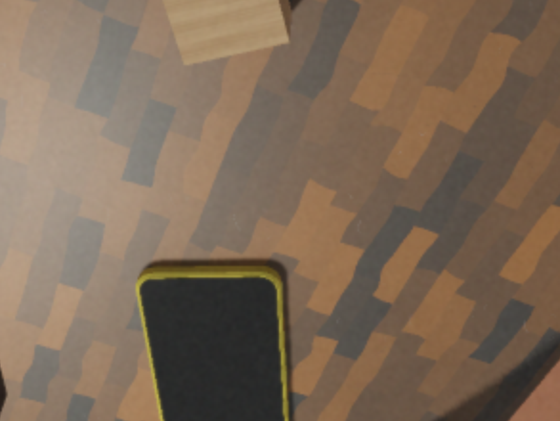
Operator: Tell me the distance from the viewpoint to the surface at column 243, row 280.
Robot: 38.8 cm.
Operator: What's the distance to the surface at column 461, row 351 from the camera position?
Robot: 41.9 cm.
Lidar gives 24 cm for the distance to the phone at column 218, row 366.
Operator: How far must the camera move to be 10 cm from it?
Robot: 14 cm.
